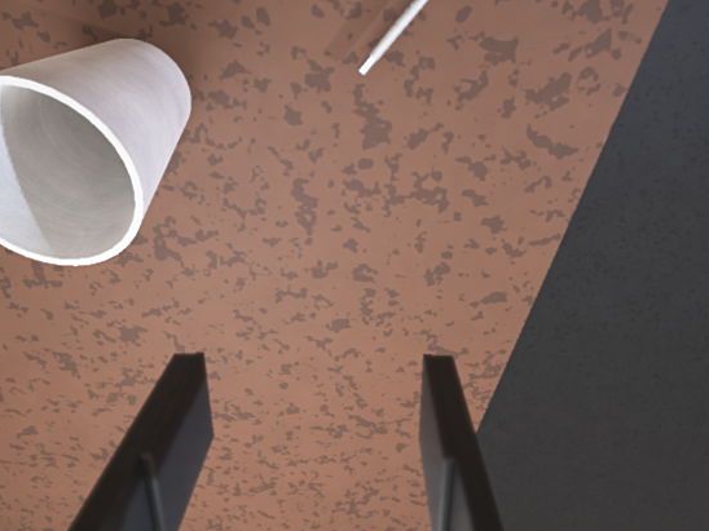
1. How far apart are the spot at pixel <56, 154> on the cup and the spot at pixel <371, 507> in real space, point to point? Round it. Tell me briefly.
It's about 0.45 metres.
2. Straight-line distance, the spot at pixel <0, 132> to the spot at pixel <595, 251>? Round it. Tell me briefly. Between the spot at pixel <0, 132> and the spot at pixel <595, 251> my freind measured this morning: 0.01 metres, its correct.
That 0.01 metres doesn't fit this picture. I'd estimate 1.31 metres.
